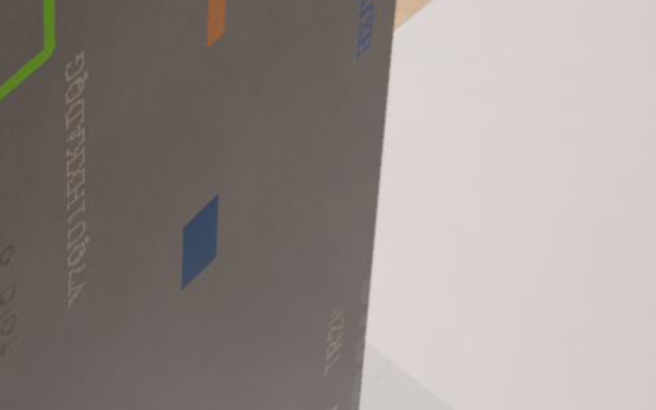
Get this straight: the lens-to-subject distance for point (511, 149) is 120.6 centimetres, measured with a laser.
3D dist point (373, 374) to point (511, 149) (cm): 62
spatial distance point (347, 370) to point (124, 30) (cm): 14.3
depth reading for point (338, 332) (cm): 49.9
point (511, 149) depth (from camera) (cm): 120.6
